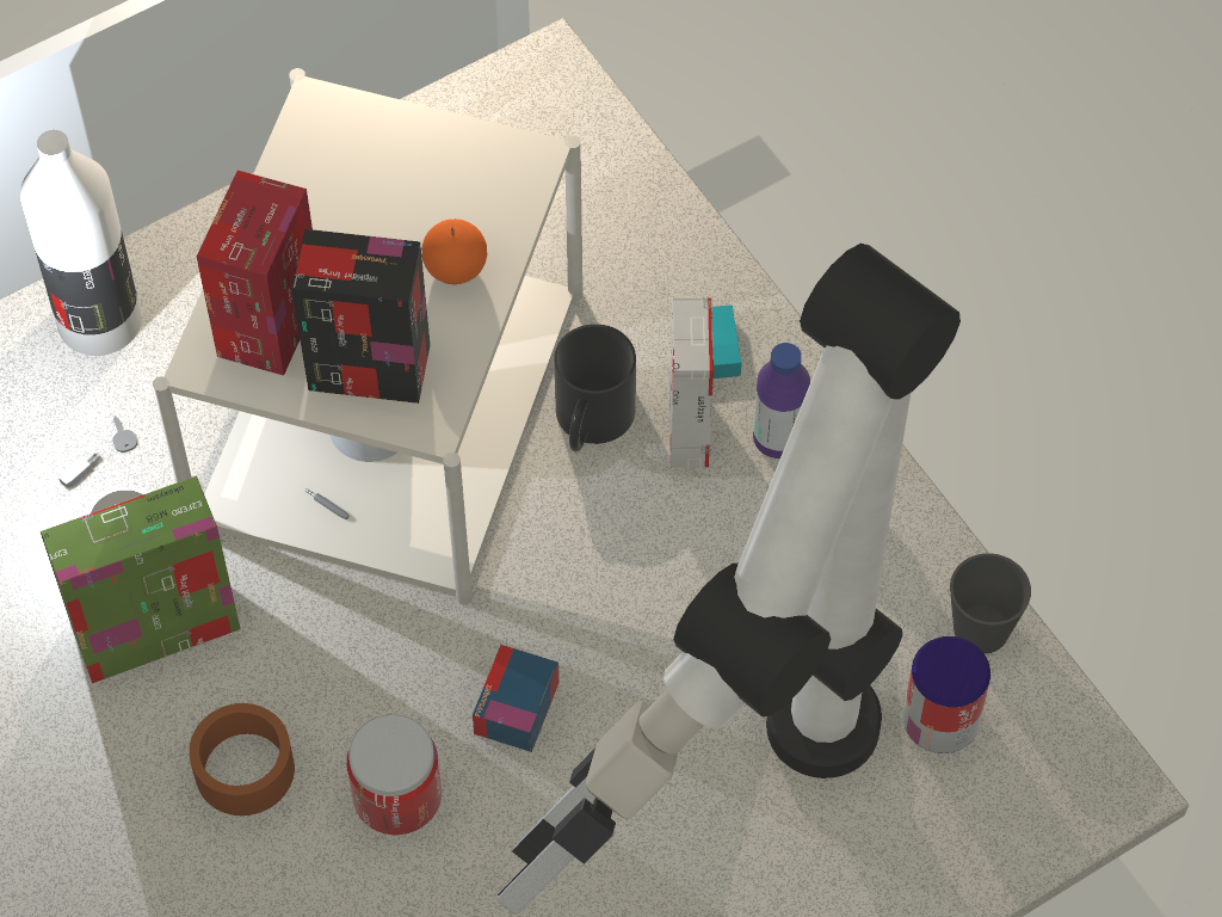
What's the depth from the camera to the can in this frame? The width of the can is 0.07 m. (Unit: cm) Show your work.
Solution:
Physical span ≈ 7.0 cm (given)
Edge pixels: (908, 687), (983, 702)
Span in pixels = sqrt((983 - 908)^2 + (702 - 687)^2) = 76 px
Focal length ≈ 3070 px
Distance from the camera = focal length * physical span / span in pixels = 3070 * 7.0 / 76 = 282.8 cm
